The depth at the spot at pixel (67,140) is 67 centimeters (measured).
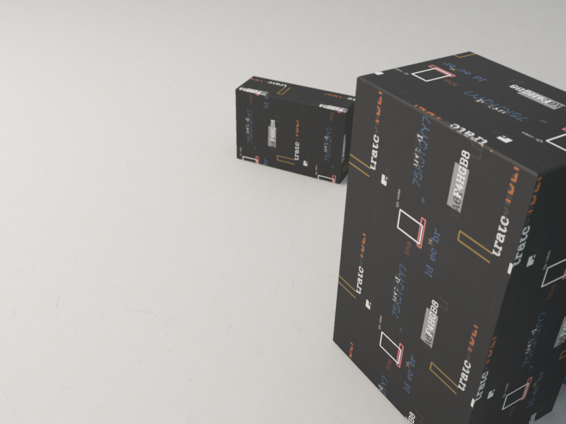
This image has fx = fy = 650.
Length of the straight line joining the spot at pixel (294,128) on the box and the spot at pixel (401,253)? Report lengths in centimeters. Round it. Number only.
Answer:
28
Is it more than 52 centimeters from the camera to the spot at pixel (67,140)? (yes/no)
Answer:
yes
